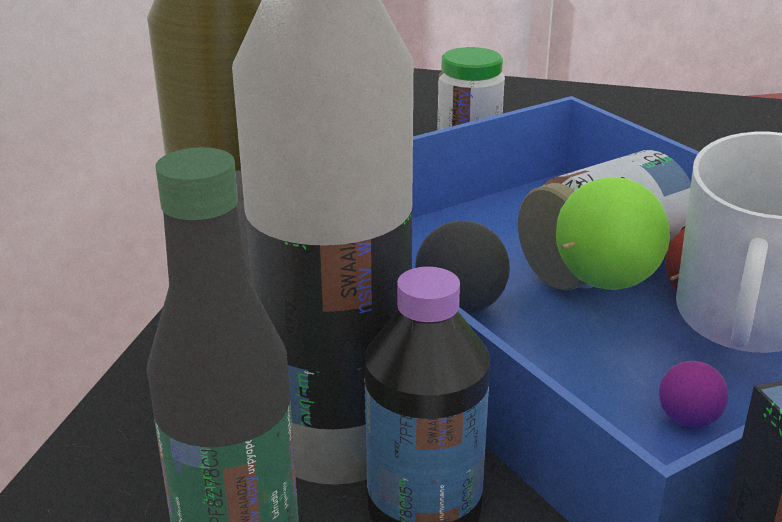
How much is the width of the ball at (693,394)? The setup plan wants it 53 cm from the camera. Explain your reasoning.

Distance ≈ 57.4 cm
Edge pixels: (662, 378), (724, 409)
Apparent size = √((724 − 662)² + (409 − 378)²) = 69 px
Focal length ≈ 970 px
True size = distance × apparent size / focal length = 57.4 × 69 / 970 = 4.1 cm
